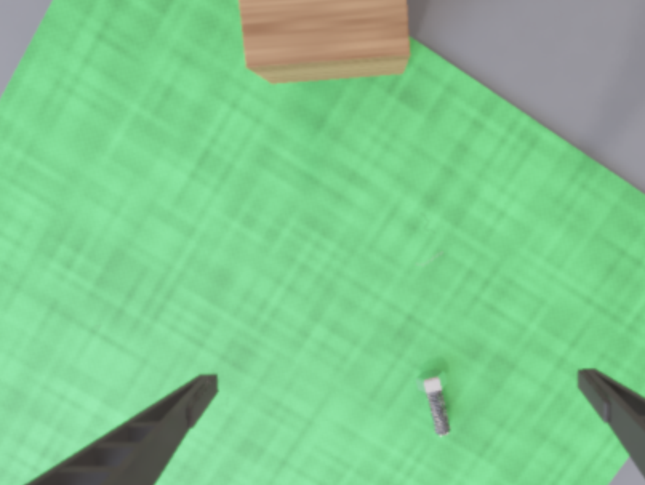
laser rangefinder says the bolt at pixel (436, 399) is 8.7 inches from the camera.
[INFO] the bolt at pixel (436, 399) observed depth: 8.7 inches.
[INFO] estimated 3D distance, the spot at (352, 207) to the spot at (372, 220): 0.3 inches.
